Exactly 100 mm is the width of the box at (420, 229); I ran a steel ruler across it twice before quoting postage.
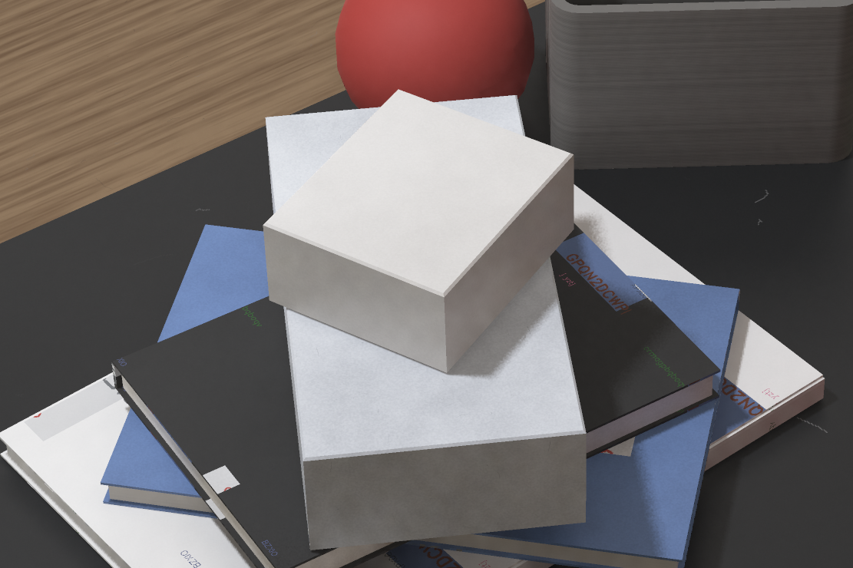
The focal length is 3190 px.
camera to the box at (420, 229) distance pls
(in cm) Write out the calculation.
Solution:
Physical span = 10.0 cm (given)
Endpoints: (307, 180), (534, 273)
Span in the image = sqrt((534 - 307)**2 + (273 - 180)**2) = 245 px
Depth = focal length * physical span / span in the image = 3190 * 10.0 / 245 = 130.2 cm
